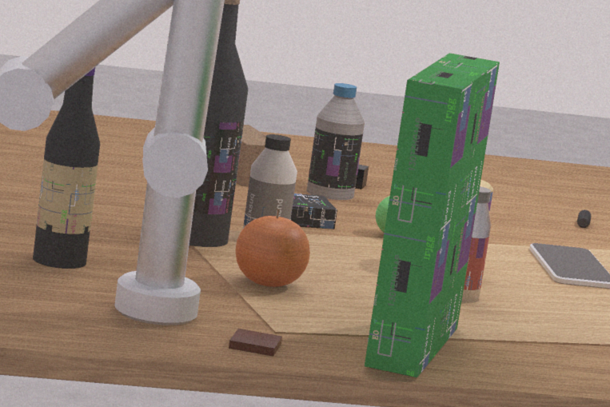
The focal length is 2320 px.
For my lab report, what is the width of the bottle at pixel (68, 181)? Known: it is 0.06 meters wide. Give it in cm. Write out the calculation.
True span = 6.0 cm (your figure)
No estimate is needed, so the answer is 6.0 cm.
